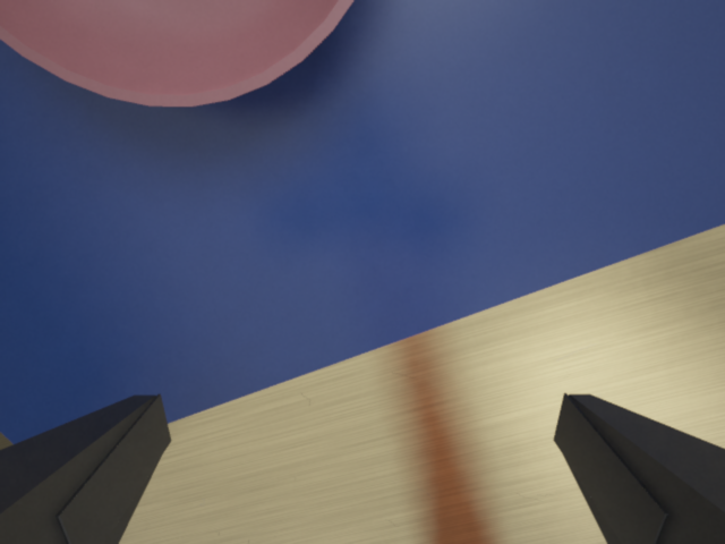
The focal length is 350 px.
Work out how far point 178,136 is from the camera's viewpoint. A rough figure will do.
The depth is 14 centimetres.

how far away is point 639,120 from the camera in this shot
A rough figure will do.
Point 639,120 sits about 13 centimetres away.

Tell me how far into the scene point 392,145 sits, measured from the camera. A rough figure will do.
Looks like 14 centimetres.

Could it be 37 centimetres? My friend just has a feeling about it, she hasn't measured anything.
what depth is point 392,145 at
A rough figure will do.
It's roughly 14 centimetres from the lens.

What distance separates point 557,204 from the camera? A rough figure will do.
About 15 centimetres.

